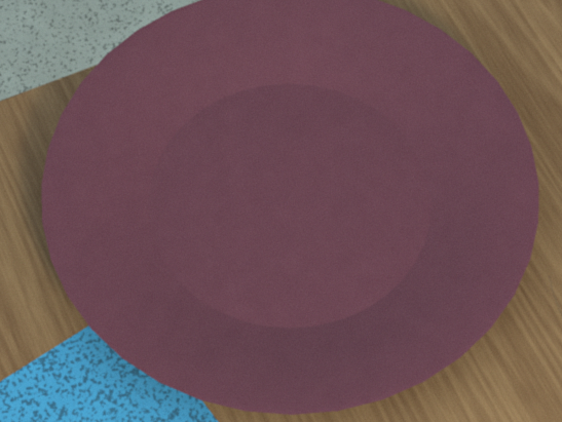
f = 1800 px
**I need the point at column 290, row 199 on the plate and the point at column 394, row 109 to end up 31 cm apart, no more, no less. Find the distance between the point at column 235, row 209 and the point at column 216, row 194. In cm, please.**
Measured in 3D, the distance from the point at column 235, row 209 to the point at column 216, row 194 is 1.4 cm.

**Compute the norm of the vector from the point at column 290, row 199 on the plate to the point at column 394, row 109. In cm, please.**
The 3D distance between the point at column 290, row 199 on the plate and the point at column 394, row 109 comes to 7.9 cm.

